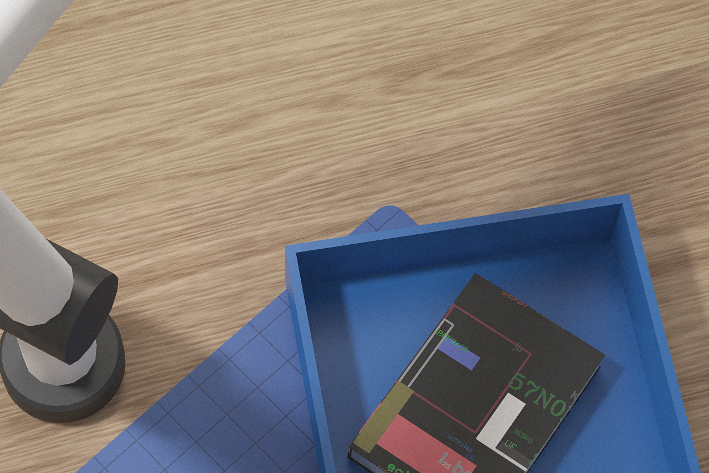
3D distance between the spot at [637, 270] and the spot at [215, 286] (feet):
1.2
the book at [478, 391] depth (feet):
5.8
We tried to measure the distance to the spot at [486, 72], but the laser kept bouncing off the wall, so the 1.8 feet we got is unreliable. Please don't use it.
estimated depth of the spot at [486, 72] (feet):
9.3
